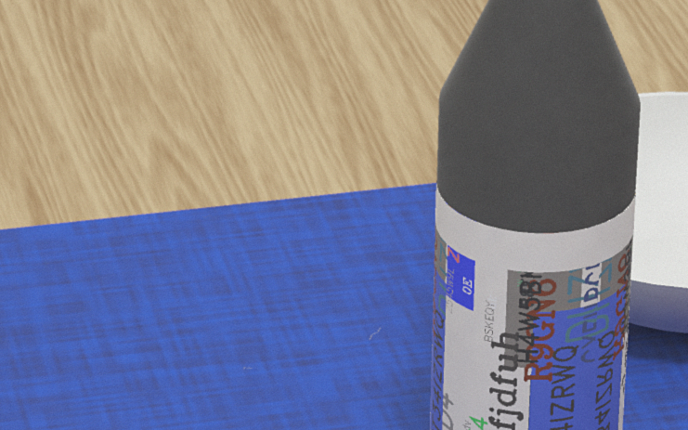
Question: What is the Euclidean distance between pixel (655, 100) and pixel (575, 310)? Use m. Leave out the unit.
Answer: 0.32

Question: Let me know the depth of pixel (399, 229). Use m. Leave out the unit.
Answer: 1.69

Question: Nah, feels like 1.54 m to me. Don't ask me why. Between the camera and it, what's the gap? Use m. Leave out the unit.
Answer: 1.69

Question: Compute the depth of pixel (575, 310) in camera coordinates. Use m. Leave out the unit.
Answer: 1.4

